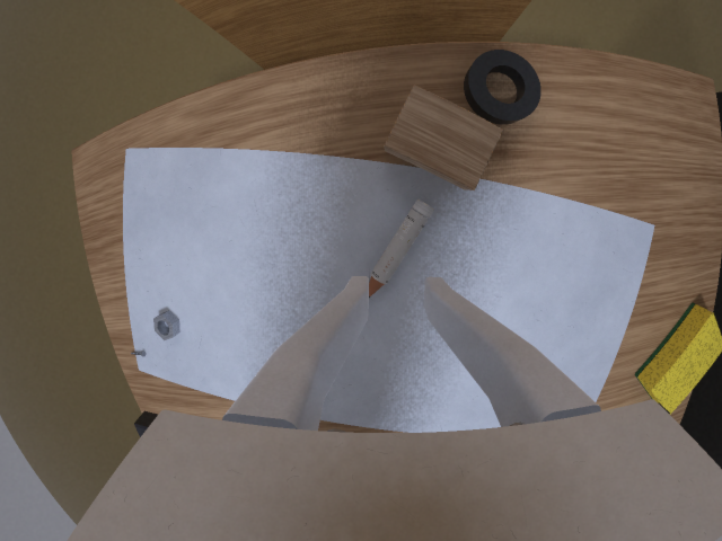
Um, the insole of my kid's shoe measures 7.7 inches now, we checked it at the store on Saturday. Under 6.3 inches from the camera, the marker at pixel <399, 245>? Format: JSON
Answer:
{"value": false}
